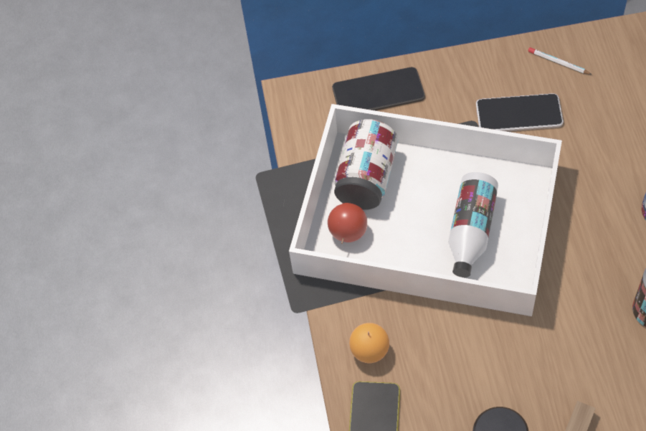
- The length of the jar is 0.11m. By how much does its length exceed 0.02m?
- 0.09m
